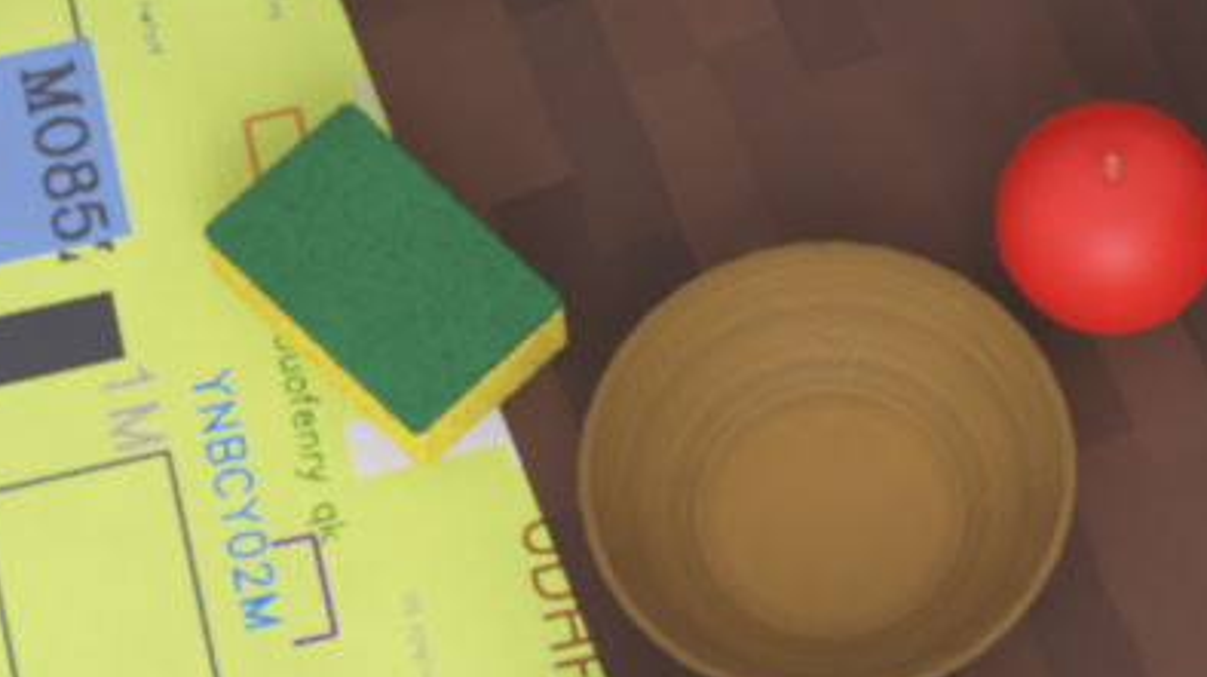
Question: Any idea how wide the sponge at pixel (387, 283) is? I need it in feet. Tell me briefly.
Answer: Around 0.2 ft across.

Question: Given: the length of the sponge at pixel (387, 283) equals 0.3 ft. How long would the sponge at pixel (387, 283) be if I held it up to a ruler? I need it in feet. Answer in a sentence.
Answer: I'll go with the given 0.3 ft.

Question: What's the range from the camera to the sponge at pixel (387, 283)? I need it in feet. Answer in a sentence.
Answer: The depth is 6.4 ft.

